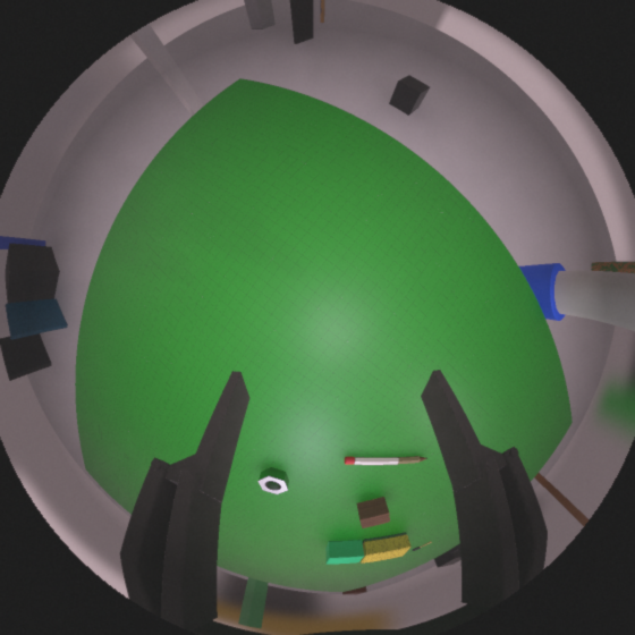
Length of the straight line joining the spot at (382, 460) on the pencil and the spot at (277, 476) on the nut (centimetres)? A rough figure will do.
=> 12 cm
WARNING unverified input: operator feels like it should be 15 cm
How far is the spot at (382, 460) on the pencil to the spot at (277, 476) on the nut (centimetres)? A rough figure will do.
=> 12 cm
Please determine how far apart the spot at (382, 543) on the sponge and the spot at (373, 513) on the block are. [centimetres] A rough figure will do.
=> 17 cm
